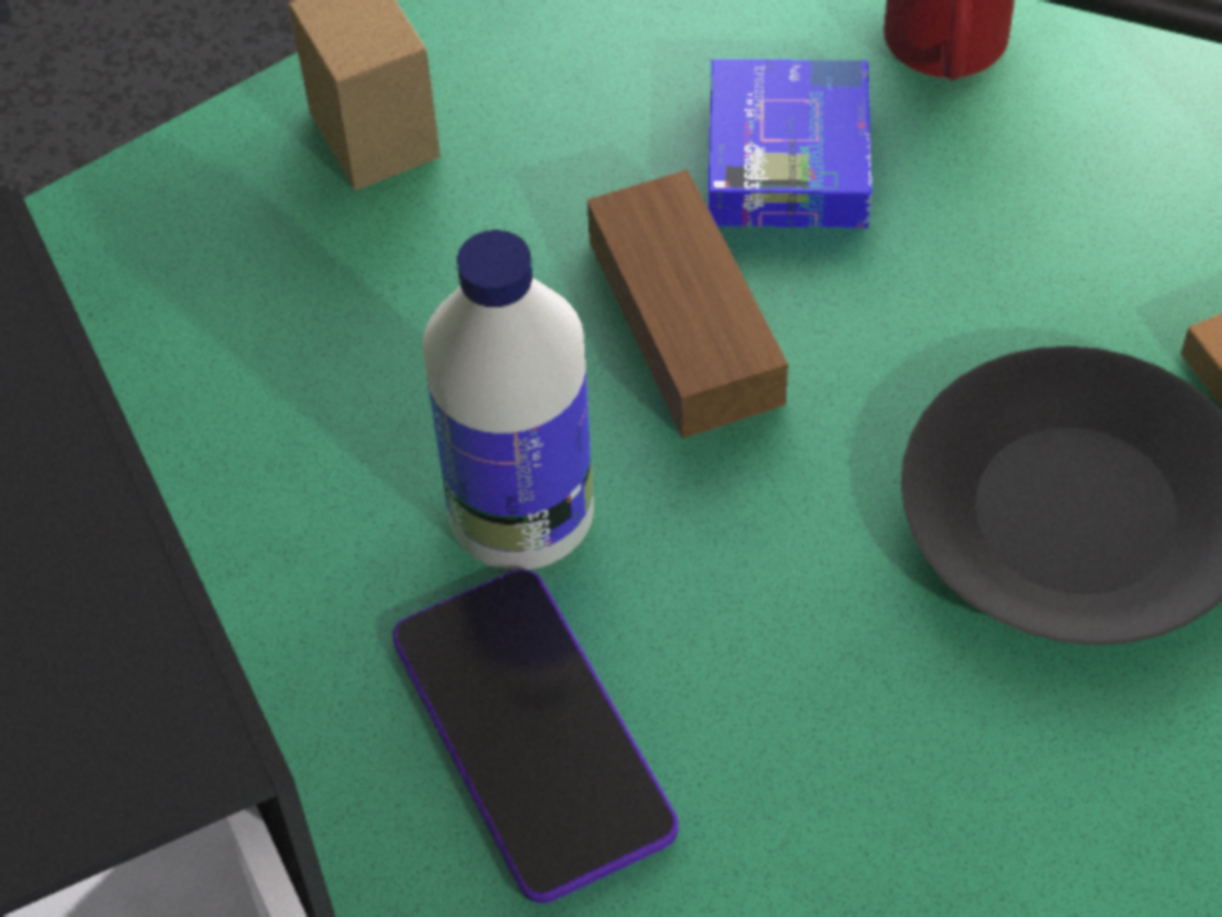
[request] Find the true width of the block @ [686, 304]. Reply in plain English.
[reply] That'd be about 0.06 m.
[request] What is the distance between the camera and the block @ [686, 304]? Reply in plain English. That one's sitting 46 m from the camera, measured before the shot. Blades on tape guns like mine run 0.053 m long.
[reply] That 46 m doesn't fit this picture. I'd estimate 1.13 m.
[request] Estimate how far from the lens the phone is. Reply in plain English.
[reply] About 1.03 m from the camera.
